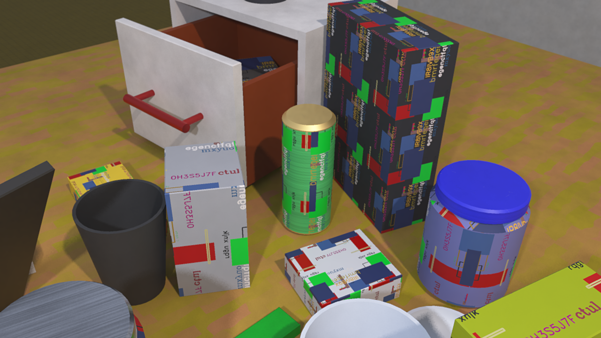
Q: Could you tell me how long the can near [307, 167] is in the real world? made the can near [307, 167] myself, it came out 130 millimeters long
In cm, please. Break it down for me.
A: True span ~ 13.0 cm (your figure)
Answer: 13.0 cm
